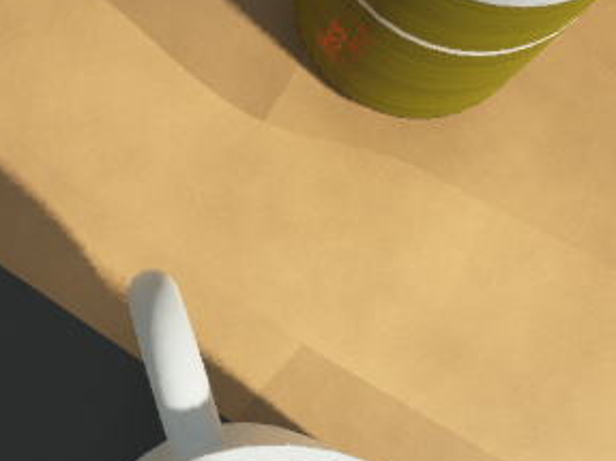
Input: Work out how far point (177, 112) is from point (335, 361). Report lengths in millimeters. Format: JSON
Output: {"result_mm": 78}
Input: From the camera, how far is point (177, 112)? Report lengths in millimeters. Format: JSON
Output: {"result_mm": 216}
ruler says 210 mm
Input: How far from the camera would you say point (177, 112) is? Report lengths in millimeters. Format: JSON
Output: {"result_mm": 210}
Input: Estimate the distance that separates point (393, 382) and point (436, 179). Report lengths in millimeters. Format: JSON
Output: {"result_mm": 54}
